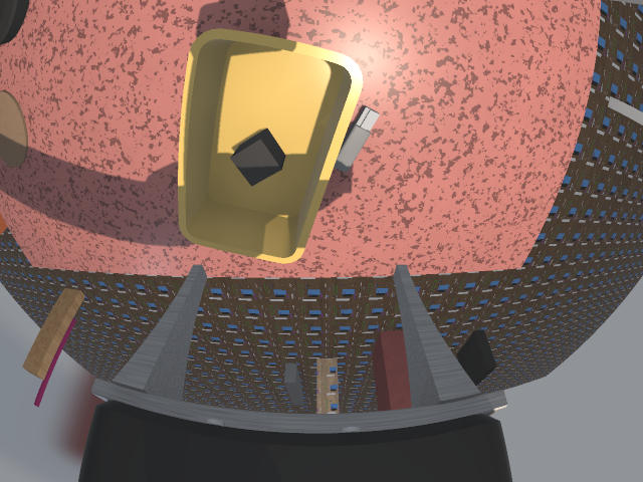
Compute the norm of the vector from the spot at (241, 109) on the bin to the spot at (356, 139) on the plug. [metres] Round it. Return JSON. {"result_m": 0.09}
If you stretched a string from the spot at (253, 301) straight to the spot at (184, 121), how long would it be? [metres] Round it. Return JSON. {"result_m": 1.77}
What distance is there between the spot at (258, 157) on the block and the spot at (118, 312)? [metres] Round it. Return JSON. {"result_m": 2.68}
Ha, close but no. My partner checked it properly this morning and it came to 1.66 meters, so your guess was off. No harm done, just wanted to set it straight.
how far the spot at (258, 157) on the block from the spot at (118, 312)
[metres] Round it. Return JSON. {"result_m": 1.66}
